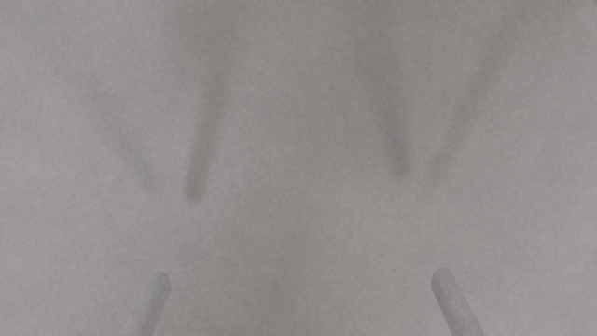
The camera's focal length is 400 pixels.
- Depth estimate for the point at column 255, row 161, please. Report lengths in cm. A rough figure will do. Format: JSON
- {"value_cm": 16}
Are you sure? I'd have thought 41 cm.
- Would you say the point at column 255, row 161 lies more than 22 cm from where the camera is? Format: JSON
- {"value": false}
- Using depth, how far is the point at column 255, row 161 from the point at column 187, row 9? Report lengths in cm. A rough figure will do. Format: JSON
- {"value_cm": 6}
